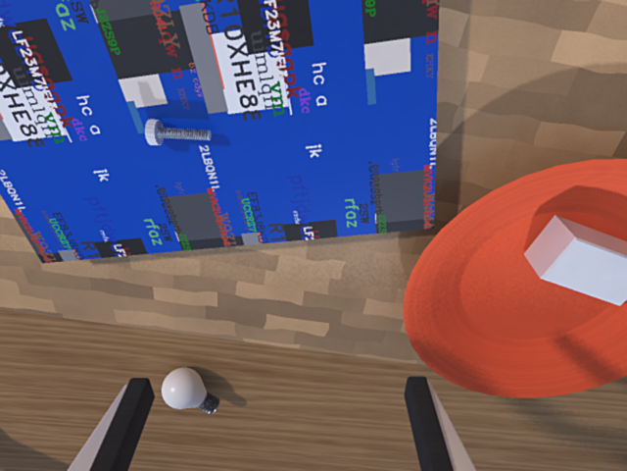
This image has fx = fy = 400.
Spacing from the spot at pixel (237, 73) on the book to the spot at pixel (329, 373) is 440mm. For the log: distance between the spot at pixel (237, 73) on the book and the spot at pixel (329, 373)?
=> 440mm
